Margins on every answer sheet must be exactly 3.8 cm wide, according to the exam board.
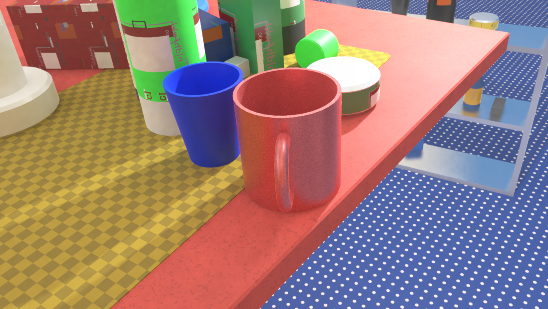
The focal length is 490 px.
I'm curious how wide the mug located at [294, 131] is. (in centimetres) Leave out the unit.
8.1

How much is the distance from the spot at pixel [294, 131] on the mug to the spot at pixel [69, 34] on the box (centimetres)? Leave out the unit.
43.3

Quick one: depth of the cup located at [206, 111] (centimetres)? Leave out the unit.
42.2

